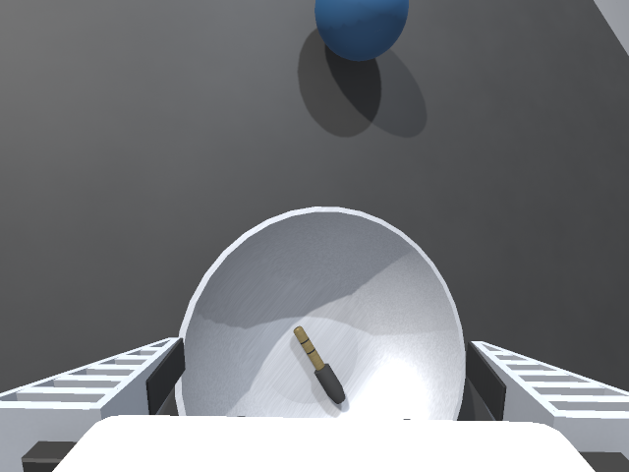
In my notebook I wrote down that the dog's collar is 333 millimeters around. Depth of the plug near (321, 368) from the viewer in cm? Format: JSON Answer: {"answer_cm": 23.5}
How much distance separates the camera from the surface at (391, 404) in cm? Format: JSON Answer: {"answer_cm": 24.2}
